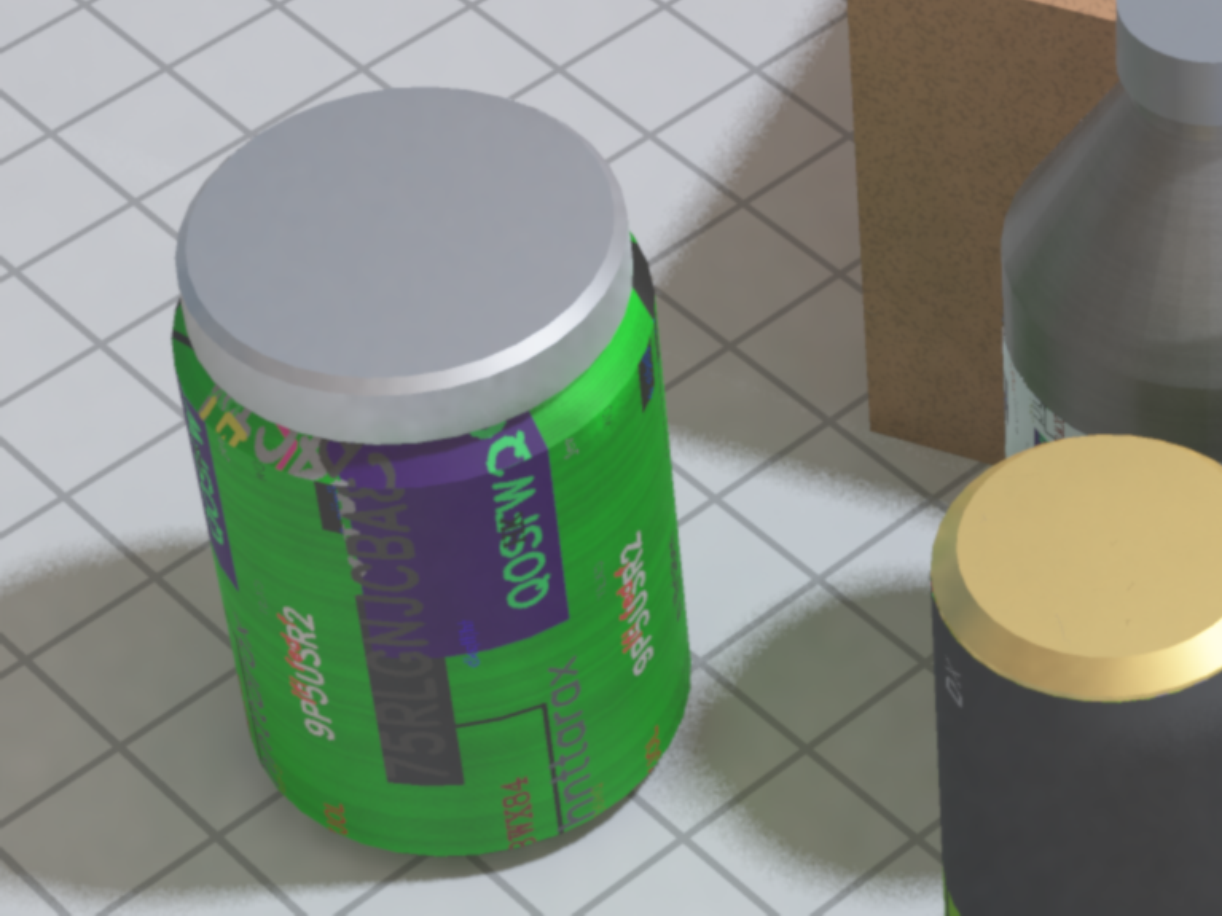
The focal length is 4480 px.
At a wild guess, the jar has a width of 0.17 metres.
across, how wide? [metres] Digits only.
0.078

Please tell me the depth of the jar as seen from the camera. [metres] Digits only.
0.722

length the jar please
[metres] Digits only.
0.136

